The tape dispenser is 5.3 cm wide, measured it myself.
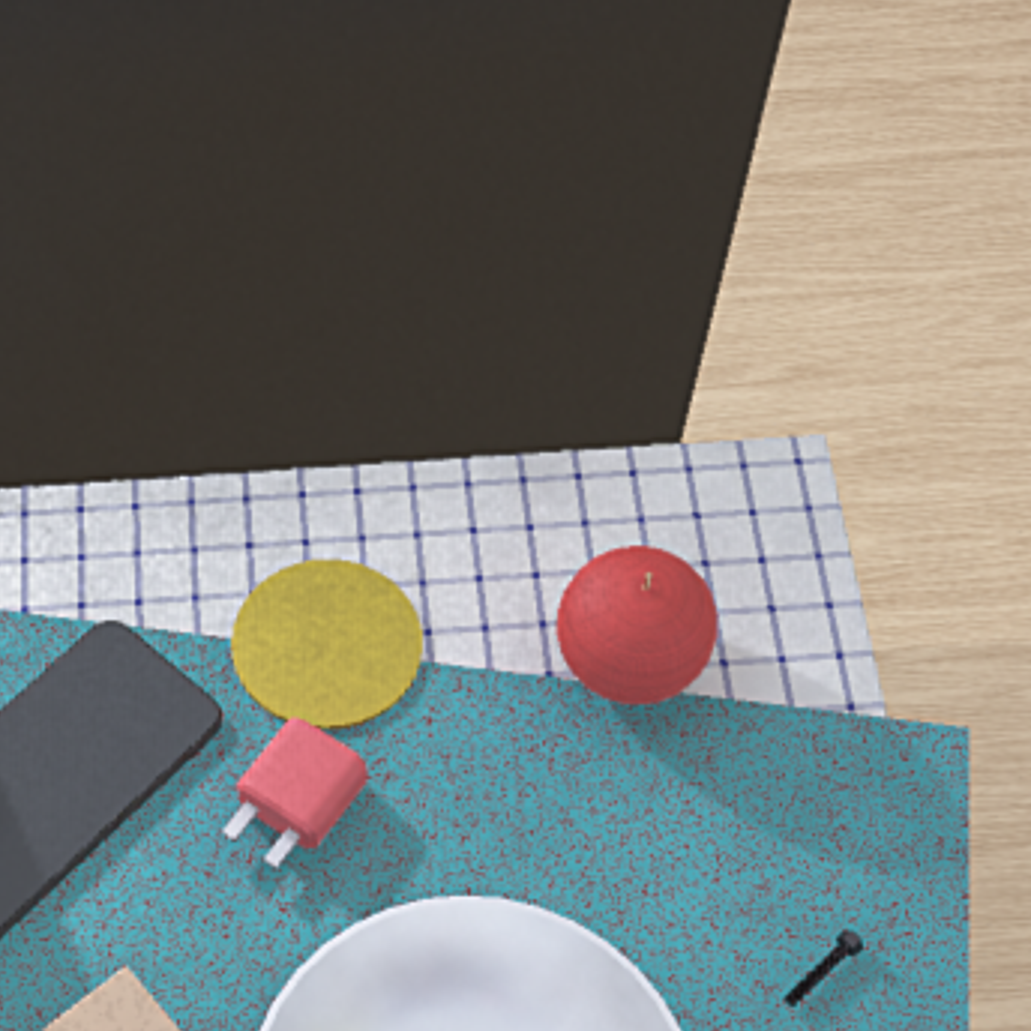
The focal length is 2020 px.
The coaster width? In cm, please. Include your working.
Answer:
Depth ≈ 91.2 cm
Opposite edges: (232, 644), (421, 644)
Apparent size = 421 - 232 = 189 px
True size = depth · apparent size / focal length = 91.2 · 189 / 2020 = 8.5 cm
